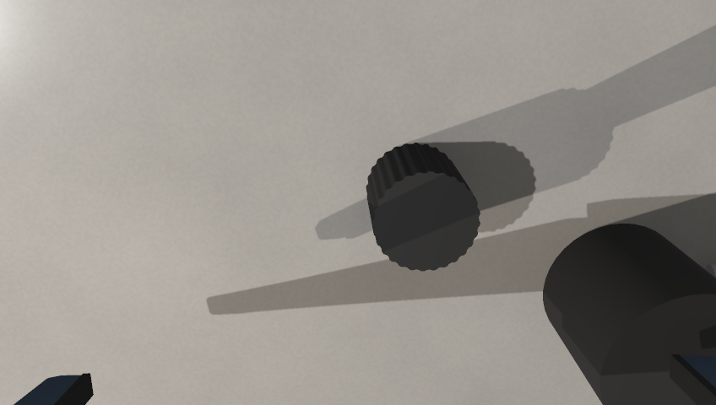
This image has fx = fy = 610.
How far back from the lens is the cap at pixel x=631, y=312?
10.5 cm.

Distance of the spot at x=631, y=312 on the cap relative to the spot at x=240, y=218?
7.6 cm.

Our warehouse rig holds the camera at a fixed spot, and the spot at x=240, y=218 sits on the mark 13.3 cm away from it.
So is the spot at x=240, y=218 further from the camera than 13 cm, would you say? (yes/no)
Yes.

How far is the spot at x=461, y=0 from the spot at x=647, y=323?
7 cm.

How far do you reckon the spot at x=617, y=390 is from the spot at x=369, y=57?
8 cm.

